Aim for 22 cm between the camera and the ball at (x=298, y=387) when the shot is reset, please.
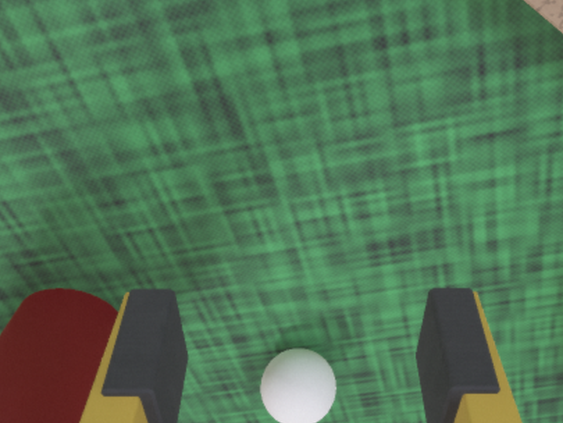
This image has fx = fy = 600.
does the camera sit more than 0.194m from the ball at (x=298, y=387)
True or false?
True.

